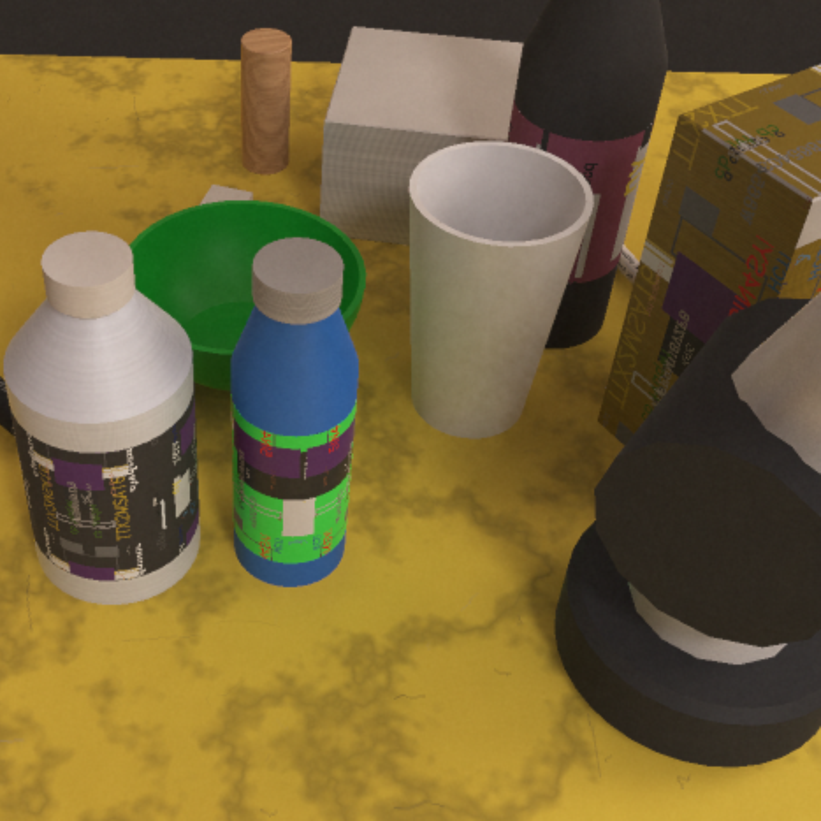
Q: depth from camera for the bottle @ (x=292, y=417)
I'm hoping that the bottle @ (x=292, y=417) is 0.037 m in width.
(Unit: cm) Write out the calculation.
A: Actual span ≈ 4.3 cm
Opposite edges: (232, 412), (354, 412)
Span in pixels = 354 - 232 = 122 px
Focal length ≈ 1270 px
Depth = focal length × actual span / span in pixels = 1270 × 4.3 / 122 = 44.8 cm
